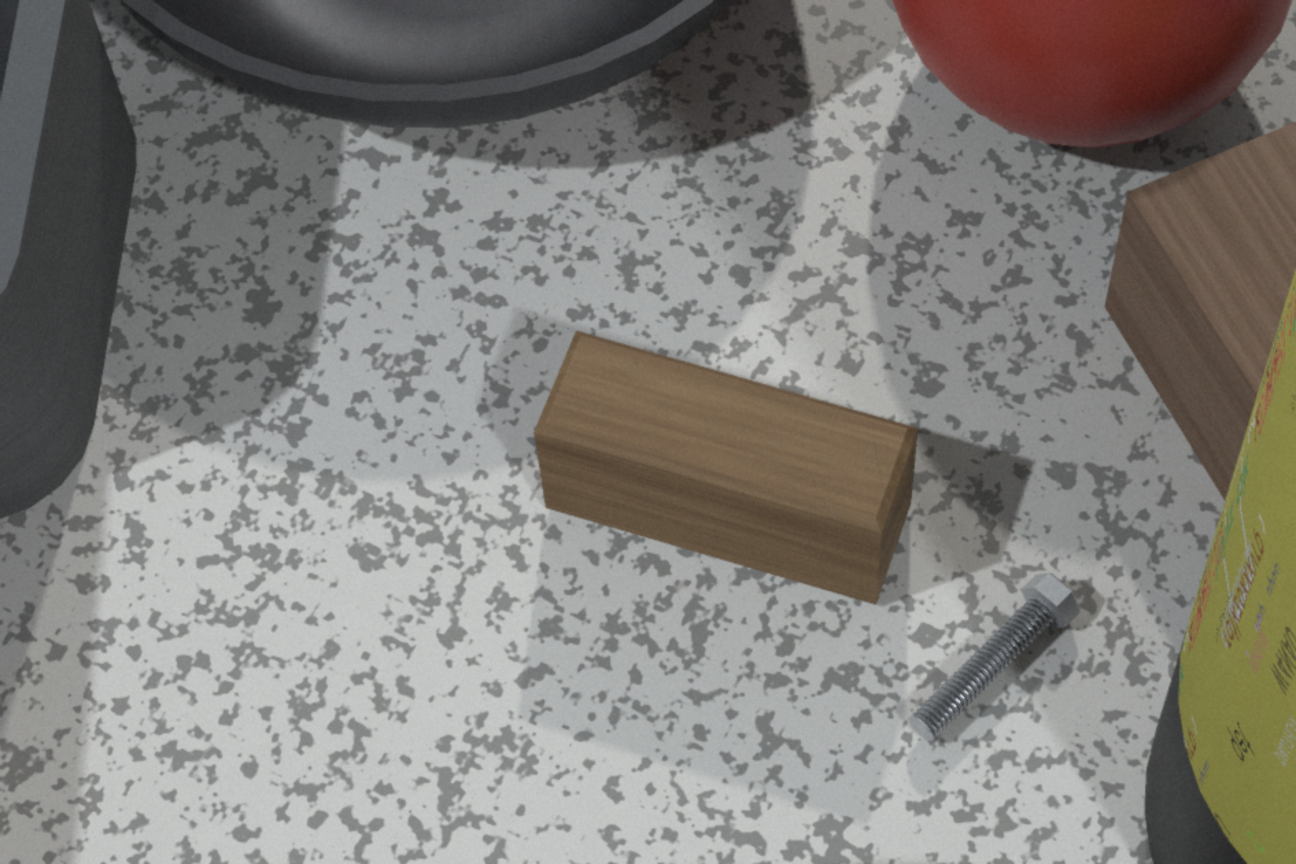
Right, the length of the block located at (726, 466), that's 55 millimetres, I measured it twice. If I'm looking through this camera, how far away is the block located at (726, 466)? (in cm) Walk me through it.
Physical size = 5.5 cm (from the question)
Opposite edges: (542, 413), (905, 519)
Size in pixels = sqrt((905 - 542)^2 + (519 - 413)^2) = 378 px
Focal length: about 2860 px
Depth = focal length * physical size / size in pixels = 2860 * 5.5 / 378 = 41.6 cm
